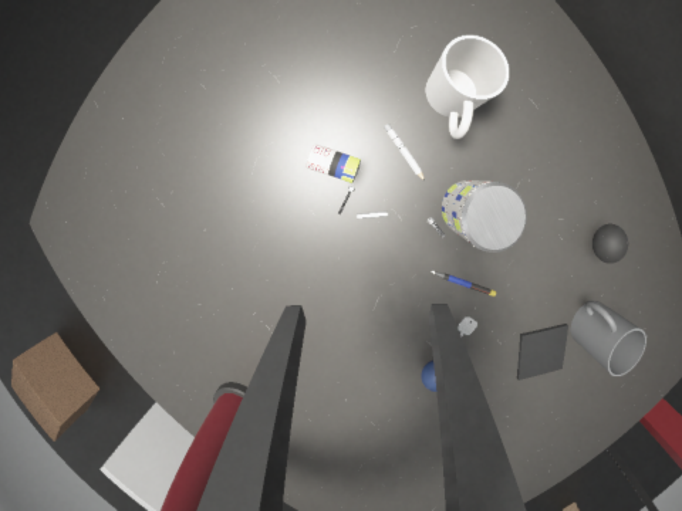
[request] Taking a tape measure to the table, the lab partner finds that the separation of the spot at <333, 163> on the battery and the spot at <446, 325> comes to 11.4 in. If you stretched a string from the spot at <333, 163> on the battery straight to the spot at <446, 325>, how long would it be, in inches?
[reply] 11.4 in
